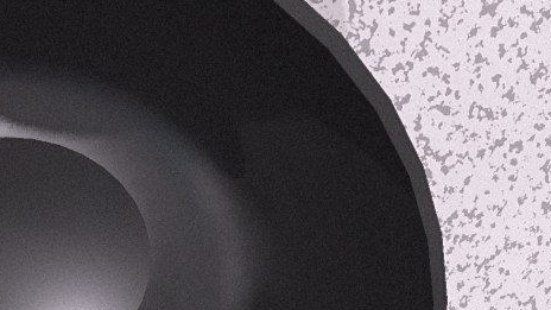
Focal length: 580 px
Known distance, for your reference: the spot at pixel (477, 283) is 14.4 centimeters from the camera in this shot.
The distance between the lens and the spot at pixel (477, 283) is 14.4 centimeters.
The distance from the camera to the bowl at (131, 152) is 10.1 centimeters.
